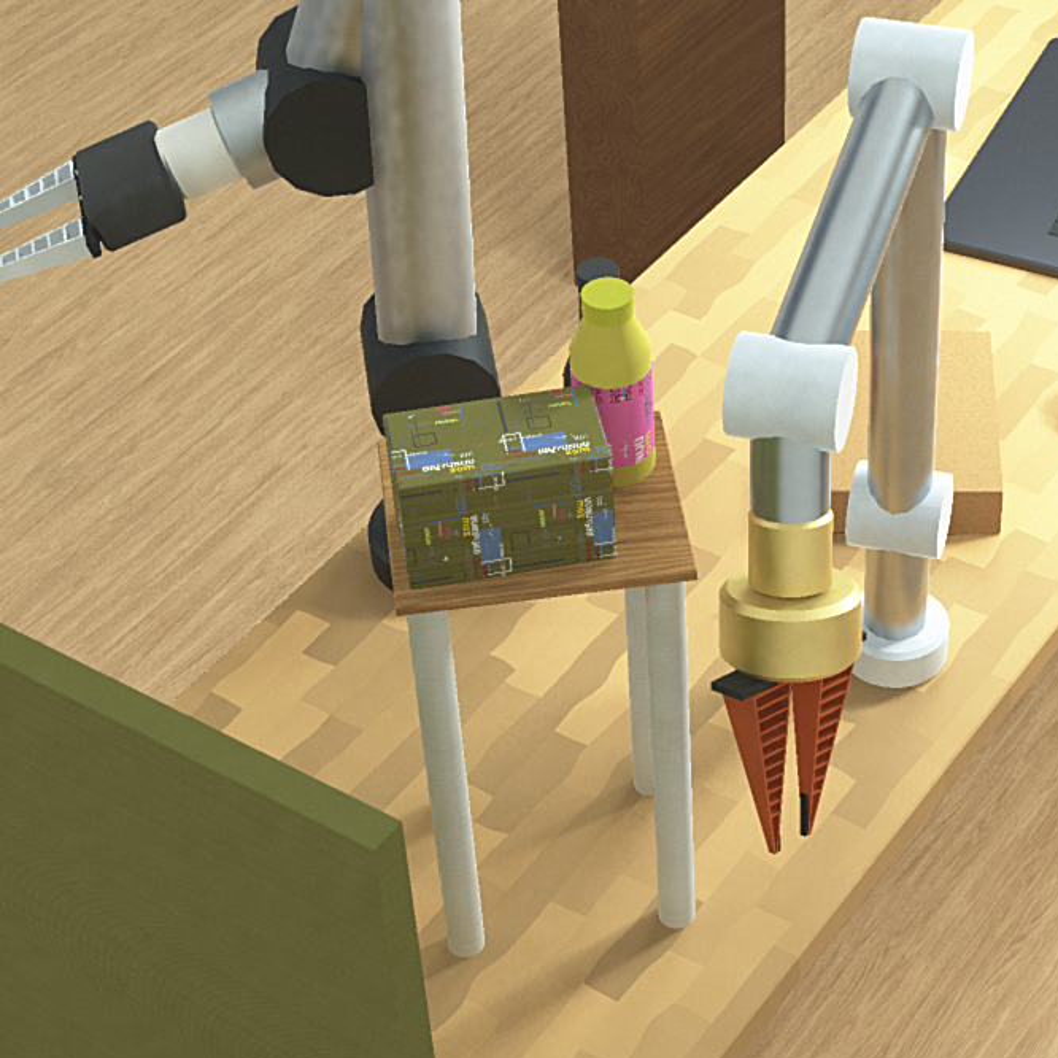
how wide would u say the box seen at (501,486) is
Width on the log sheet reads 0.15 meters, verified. 0.15 meters
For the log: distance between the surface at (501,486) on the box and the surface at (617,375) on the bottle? about 0.12 meters
